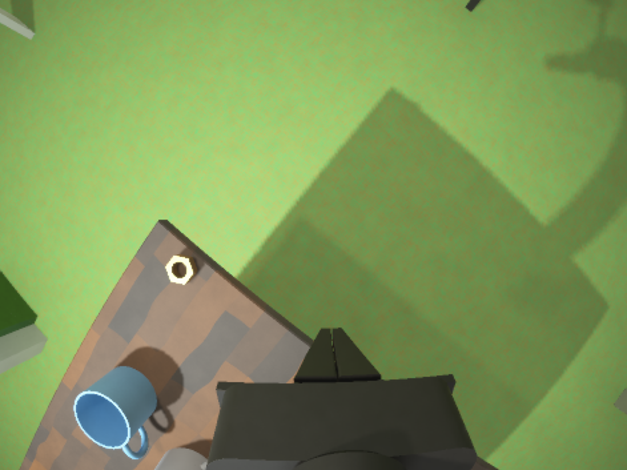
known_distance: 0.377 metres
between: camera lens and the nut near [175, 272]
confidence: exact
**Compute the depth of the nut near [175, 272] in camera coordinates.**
0.377 metres from the camera.

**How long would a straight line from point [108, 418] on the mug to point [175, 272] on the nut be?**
I get 0.213 metres.

